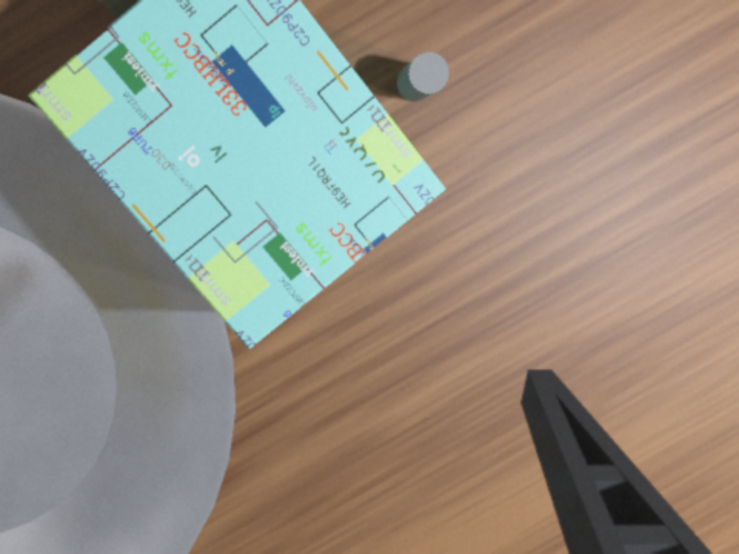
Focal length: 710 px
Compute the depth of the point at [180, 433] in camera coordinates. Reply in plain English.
The z-distance from the camera to the point at [180, 433] is 11.3 in.
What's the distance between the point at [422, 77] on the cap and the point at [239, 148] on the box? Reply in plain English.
Taking depth into account, the point at [422, 77] on the cap and the point at [239, 148] on the box are 3.6 in apart.
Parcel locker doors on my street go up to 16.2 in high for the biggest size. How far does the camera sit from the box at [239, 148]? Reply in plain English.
The distance between the lens and the box at [239, 148] is 7.9 in.
